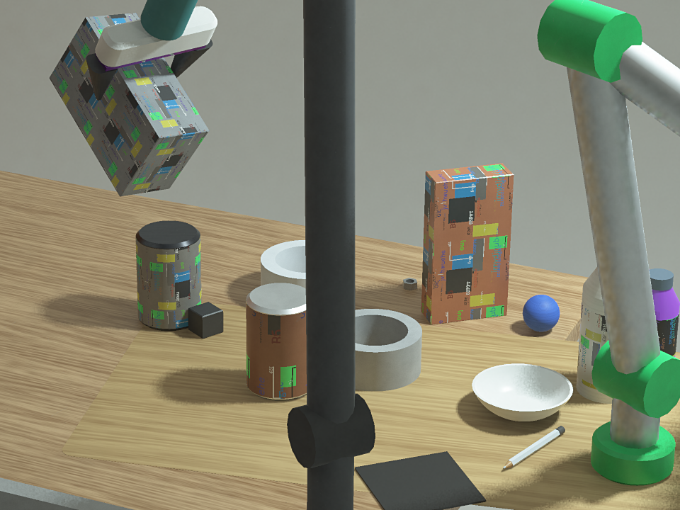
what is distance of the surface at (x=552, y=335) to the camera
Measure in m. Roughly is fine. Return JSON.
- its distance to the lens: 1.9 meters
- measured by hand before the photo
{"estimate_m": 1.9}
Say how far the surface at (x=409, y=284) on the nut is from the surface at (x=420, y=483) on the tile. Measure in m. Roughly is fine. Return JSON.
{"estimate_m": 0.3}
